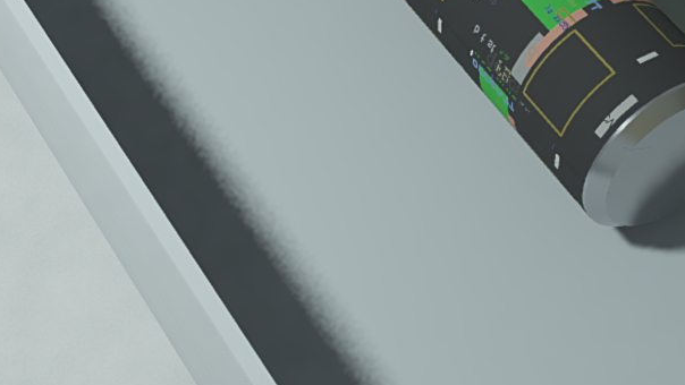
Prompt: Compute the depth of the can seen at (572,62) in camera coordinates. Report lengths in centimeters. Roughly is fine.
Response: 46 cm.

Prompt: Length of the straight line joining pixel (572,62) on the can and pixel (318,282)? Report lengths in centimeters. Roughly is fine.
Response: 9 cm.

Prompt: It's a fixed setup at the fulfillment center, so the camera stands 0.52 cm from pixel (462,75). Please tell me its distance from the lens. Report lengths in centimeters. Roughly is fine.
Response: That 0.52 cm doesn't fit this picture. I'd estimate 53 cm.

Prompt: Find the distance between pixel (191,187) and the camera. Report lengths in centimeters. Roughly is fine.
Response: 51 cm.

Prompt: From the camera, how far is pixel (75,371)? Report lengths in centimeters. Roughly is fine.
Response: 48 cm.

